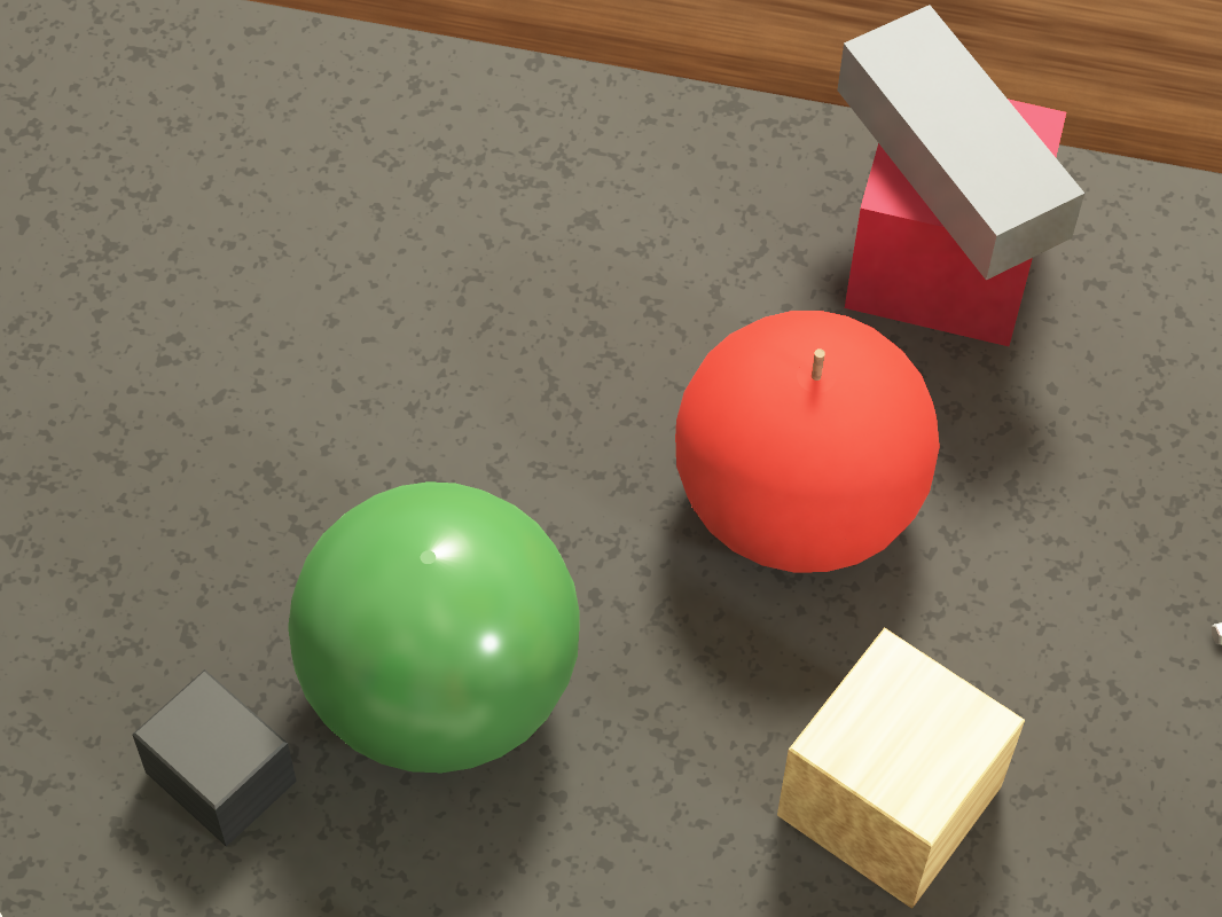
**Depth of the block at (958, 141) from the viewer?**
About 648mm

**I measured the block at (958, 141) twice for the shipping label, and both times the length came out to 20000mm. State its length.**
20000mm can't be right. It looks like about 74mm.

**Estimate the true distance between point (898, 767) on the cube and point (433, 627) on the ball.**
About 111mm

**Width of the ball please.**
About 66mm

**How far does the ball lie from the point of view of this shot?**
About 572mm

